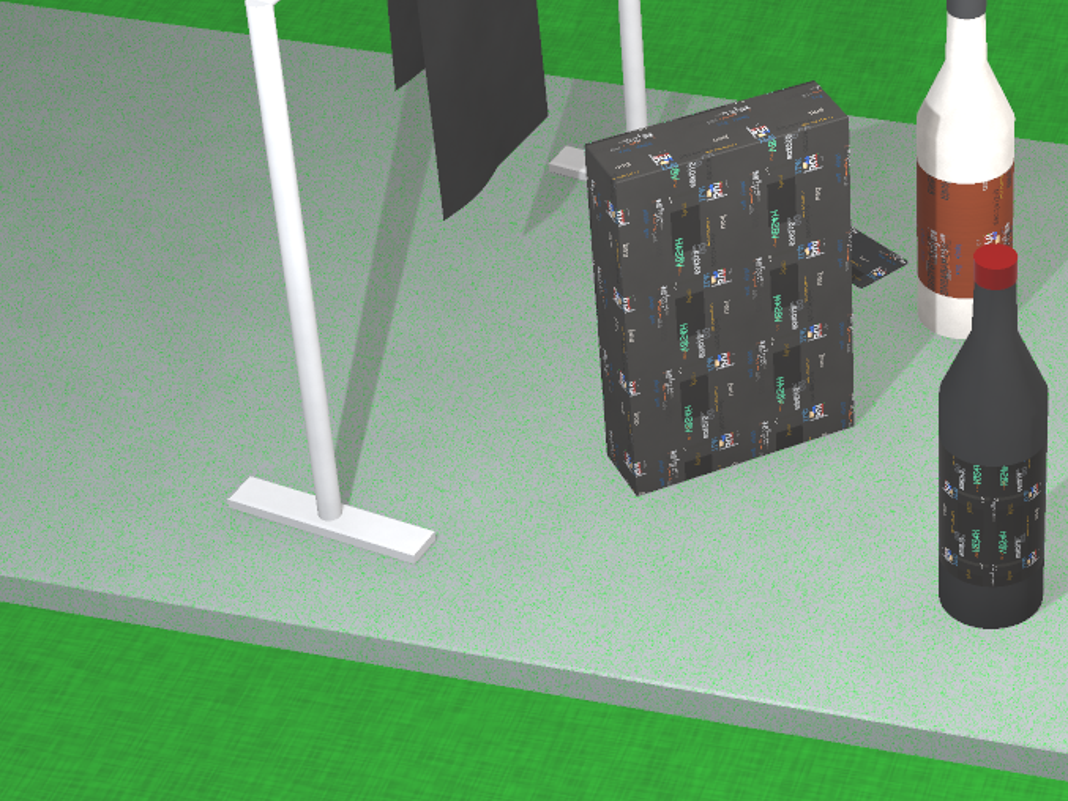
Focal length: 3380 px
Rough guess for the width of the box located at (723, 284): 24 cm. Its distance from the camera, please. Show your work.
Physical span ≈ 19.4 cm
Opposite edges: (595, 298), (851, 279)
Apparent span = √((851 − 595)² + (298 − 279)²) = 257 px
Depth = focal length × physical span / apparent span = 3380 × 19.4 / 257 = 255.1 cm
